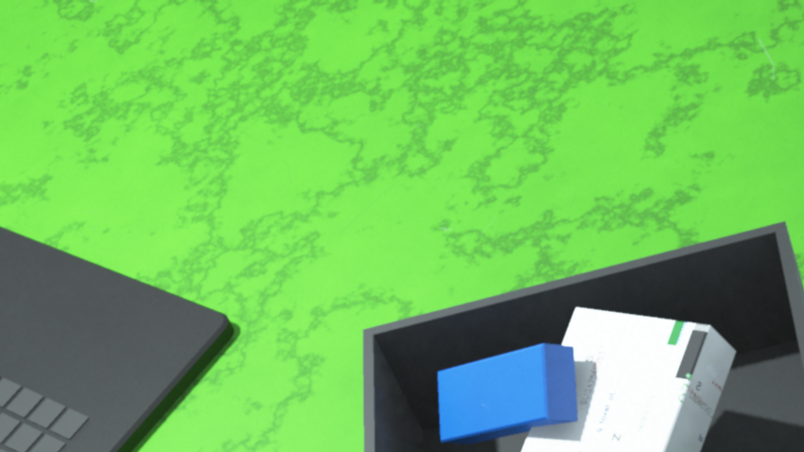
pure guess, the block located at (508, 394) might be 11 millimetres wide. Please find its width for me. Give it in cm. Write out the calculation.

Depth ≈ 89.1 cm
Edge pixels: (499, 356), (516, 433)
Span in pixels = √((516 − 499)² + (433 − 356)²) = 79 px
Focal length ≈ 2050 px
Real span = depth × span in pixels ÷ focal length = 89.1 × 79 ÷ 2050 = 3.4 cm
